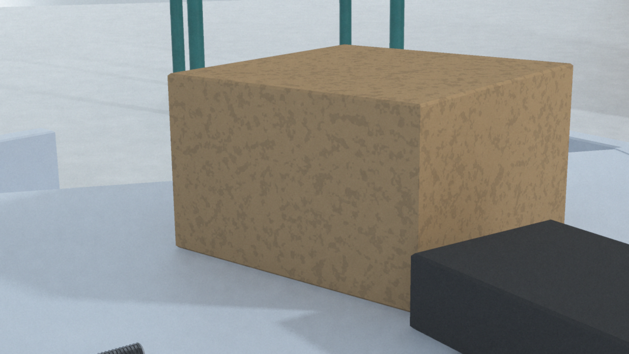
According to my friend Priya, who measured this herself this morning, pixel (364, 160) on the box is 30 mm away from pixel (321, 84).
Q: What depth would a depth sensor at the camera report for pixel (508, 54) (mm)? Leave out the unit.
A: 2328
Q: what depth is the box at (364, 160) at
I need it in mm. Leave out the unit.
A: 254
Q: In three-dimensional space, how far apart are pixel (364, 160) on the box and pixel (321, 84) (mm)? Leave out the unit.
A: 30
